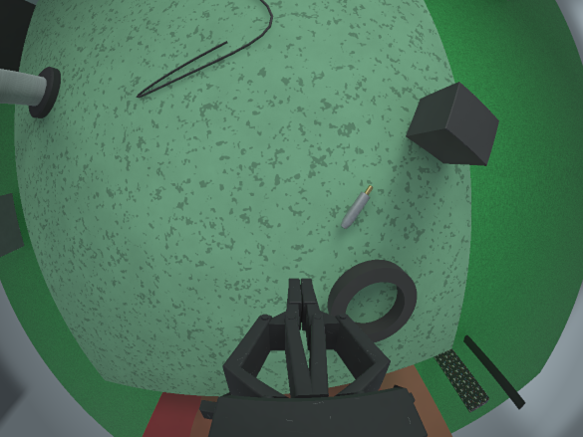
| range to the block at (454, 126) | 15.1cm. |
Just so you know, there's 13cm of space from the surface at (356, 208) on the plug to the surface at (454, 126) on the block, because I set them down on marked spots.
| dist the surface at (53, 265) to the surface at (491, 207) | 206.9cm. |
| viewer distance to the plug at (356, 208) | 23.6cm. |
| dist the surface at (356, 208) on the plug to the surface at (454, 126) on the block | 13cm. |
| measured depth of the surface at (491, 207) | 118.4cm. |
